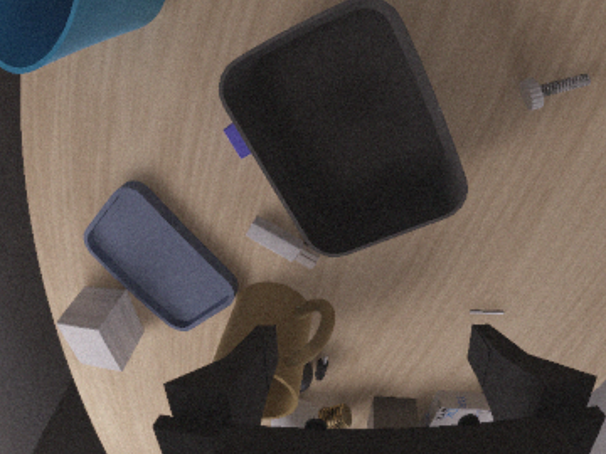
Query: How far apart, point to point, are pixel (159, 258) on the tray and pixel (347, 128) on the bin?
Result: Roughly 18.5 centimeters.
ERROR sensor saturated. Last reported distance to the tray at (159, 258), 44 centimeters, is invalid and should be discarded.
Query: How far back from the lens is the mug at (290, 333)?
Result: Roughly 26 centimeters.
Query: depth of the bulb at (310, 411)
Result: Somewhere near 34.3 centimeters.
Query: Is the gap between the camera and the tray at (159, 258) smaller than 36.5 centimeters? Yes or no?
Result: Yes
